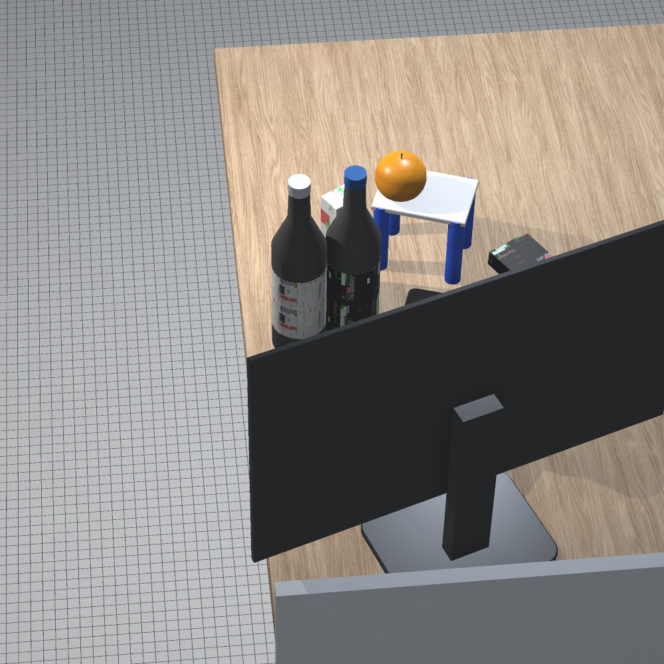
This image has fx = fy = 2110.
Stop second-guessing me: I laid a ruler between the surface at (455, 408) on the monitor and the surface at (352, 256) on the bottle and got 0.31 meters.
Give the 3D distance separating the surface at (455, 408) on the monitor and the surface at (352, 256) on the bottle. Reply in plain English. Straight line: 0.31 meters.
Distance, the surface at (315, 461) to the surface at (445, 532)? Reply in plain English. It comes to 0.23 meters.
